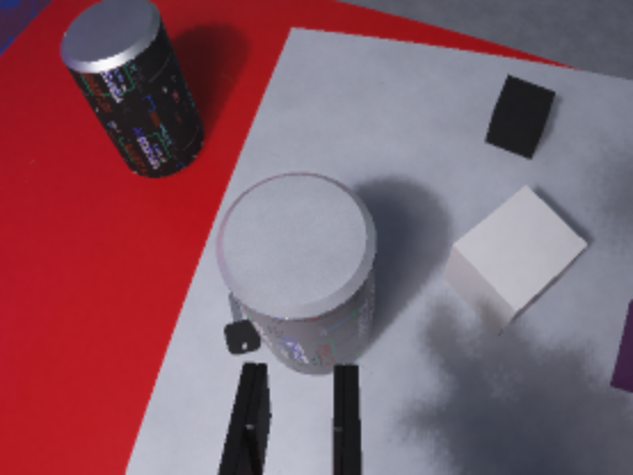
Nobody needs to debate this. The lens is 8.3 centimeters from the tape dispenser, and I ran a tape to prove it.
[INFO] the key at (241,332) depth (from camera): 32.8 centimeters
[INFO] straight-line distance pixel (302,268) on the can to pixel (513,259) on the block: 13.2 centimeters
